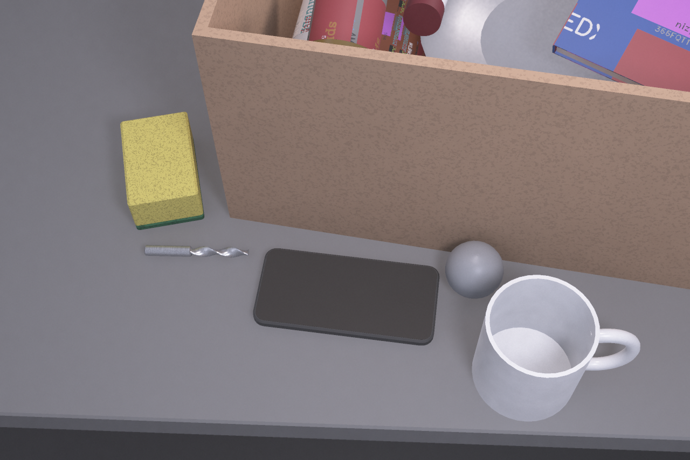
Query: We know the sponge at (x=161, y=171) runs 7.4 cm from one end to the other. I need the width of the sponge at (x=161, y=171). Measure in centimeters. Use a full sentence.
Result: The physical width of the sponge at (x=161, y=171) comes out to 4.6 cm.
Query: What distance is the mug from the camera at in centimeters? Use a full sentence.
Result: The distance between the lens and the mug is 55.5 cm.
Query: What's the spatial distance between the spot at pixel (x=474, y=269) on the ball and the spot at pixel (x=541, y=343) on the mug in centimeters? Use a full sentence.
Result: The Euclidean distance from the spot at pixel (x=474, y=269) on the ball to the spot at pixel (x=541, y=343) on the mug measures 6.2 cm.
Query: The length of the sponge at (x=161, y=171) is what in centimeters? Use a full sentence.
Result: The longest visible dimension of the sponge at (x=161, y=171) is 7.4 cm.
